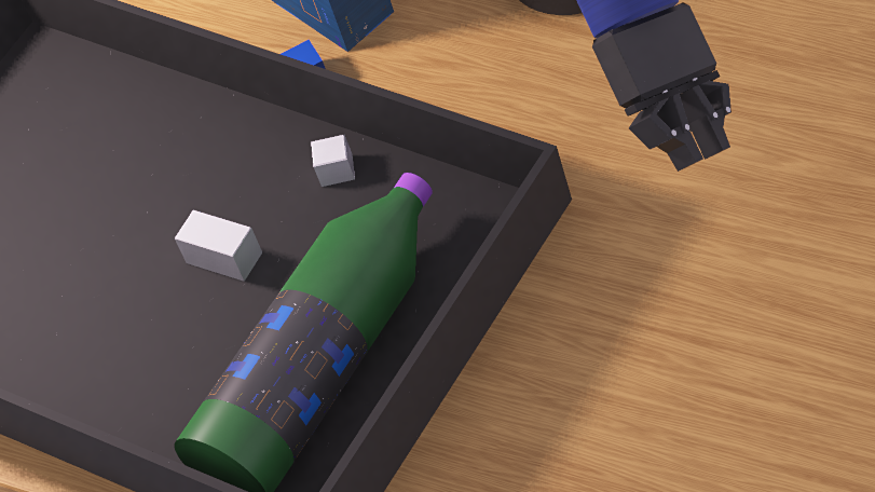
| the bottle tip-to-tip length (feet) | 1 |
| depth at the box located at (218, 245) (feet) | 7.7 |
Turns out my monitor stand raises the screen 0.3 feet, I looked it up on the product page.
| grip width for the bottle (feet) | 0.3 |
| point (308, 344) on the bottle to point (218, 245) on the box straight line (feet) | 0.6 |
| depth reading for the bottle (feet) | 7.3 |
